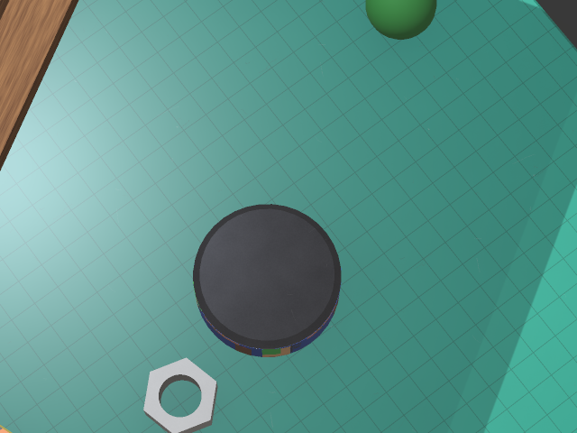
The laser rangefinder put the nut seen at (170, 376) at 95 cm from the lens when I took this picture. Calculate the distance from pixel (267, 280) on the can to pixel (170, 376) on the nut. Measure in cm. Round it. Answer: 7 cm.
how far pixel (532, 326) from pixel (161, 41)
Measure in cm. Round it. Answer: 26 cm.
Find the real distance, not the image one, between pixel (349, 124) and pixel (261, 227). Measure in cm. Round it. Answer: 9 cm.
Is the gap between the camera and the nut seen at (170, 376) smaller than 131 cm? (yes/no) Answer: Yes.
